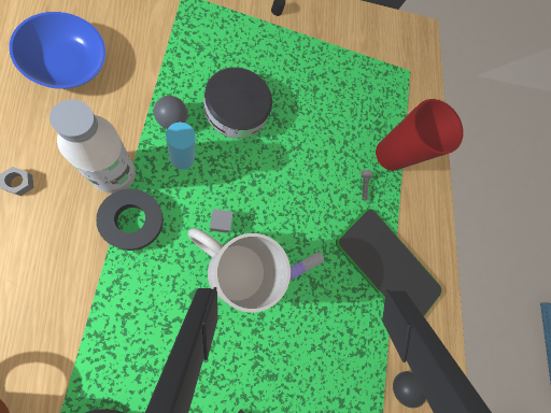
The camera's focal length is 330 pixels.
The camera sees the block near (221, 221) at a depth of 39 cm.
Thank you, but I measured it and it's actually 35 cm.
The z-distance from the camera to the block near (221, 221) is 35 cm.
